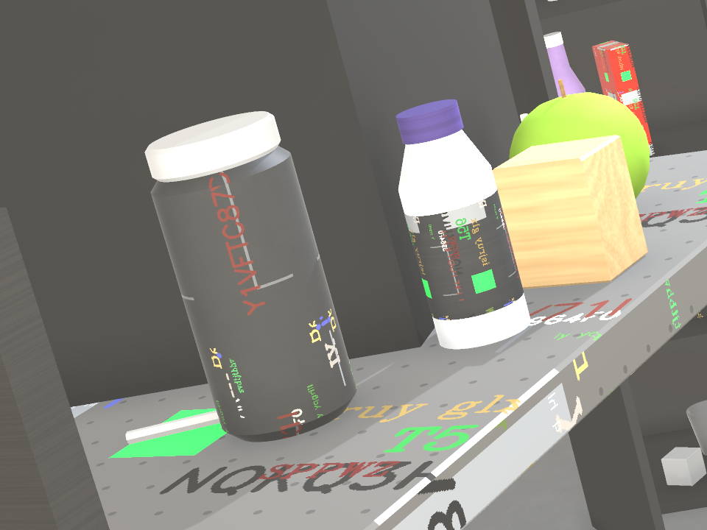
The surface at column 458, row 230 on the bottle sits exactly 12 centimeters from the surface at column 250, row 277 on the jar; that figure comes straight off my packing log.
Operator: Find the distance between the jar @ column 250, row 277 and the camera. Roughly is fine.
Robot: 84 centimeters.
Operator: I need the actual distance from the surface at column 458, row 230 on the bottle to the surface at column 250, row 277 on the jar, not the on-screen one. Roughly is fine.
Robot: 12 centimeters
